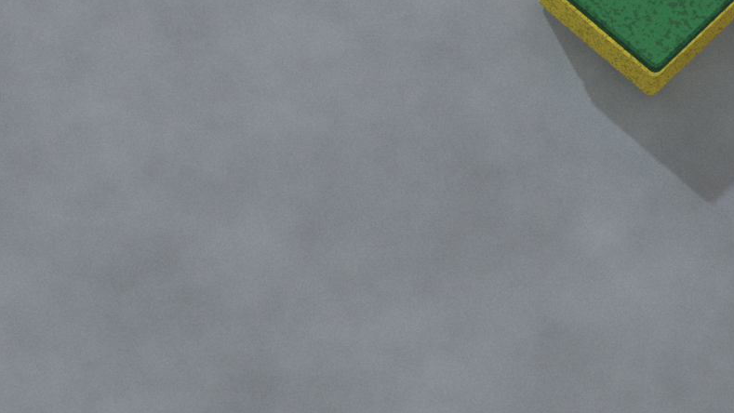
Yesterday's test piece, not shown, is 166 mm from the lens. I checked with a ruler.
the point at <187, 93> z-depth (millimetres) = 1153
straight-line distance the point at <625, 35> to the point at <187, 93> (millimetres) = 161
